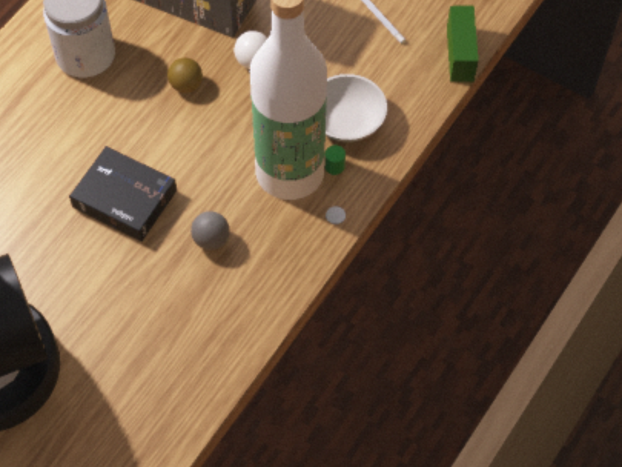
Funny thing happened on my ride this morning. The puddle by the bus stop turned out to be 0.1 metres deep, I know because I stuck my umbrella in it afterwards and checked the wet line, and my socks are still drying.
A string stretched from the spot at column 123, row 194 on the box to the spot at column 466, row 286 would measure 0.84 metres.
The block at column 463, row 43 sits 1.51 metres from the camera.
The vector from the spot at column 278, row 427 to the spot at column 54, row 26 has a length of 0.79 metres.
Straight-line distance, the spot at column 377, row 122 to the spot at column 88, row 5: 0.34 metres.
